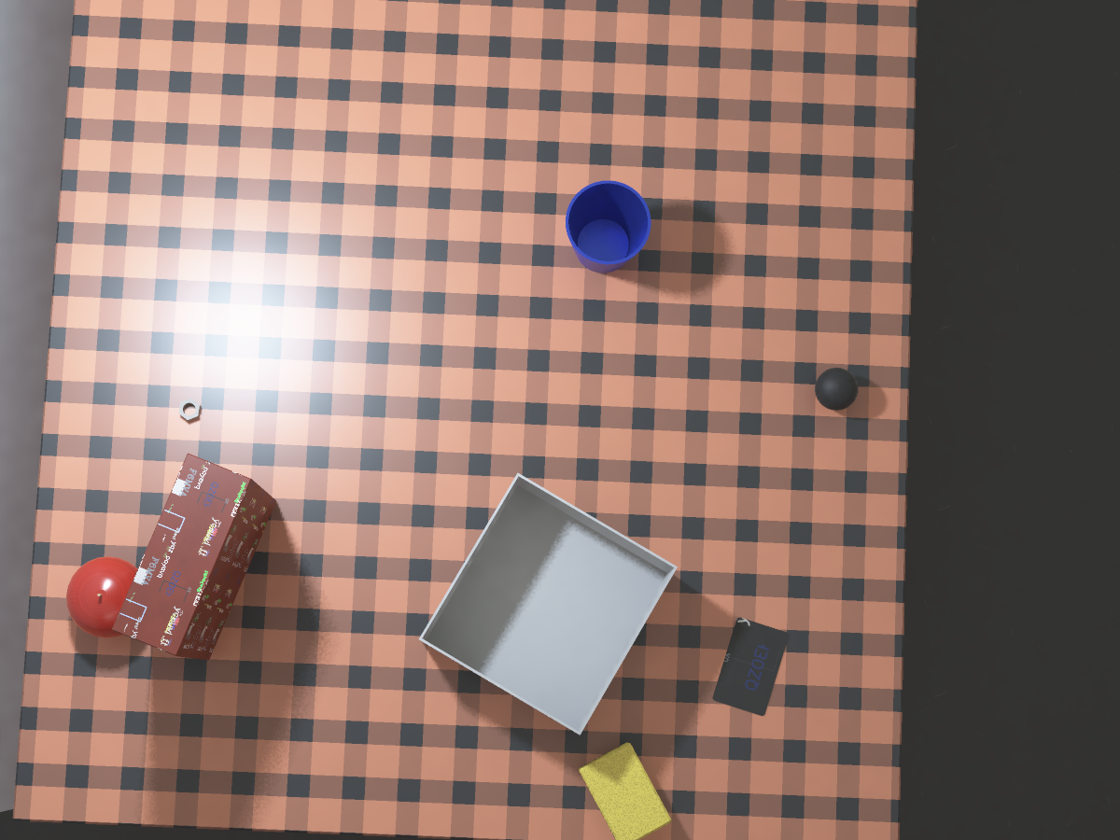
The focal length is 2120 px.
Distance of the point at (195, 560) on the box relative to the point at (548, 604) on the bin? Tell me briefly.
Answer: Straight line: 0.38 meters.
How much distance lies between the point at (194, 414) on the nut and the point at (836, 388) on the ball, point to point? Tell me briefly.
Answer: Looks like 0.63 meters.
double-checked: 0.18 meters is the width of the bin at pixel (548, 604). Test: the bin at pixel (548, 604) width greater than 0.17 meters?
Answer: yes
